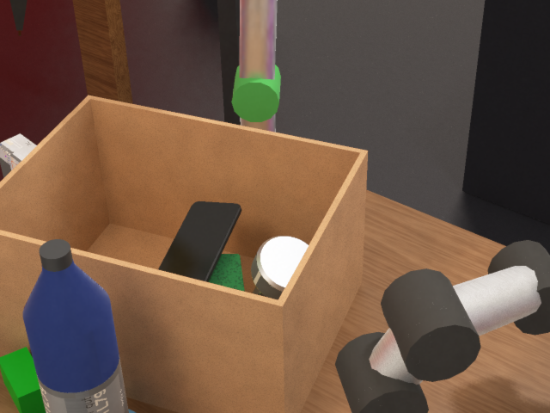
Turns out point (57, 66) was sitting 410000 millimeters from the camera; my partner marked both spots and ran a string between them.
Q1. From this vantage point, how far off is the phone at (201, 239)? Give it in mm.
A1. 1235 millimeters

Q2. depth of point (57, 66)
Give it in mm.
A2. About 3311 millimeters, going by the photo. Is 410000 millimeters a typo?

